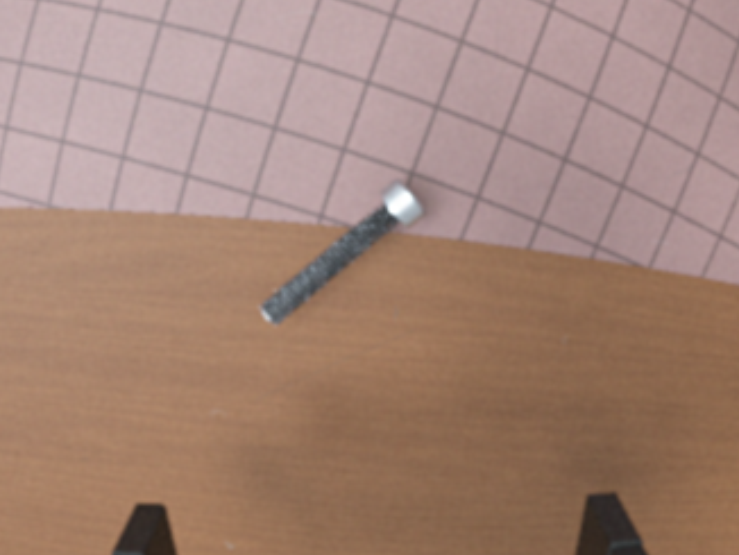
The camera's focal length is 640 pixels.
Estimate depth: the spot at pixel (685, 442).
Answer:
197 millimeters
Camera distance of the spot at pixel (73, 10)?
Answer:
154 millimeters
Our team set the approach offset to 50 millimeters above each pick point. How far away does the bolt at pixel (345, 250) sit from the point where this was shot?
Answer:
166 millimeters
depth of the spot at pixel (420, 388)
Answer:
188 millimeters
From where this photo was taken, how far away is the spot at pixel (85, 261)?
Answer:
173 millimeters
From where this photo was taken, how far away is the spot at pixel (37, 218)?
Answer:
169 millimeters
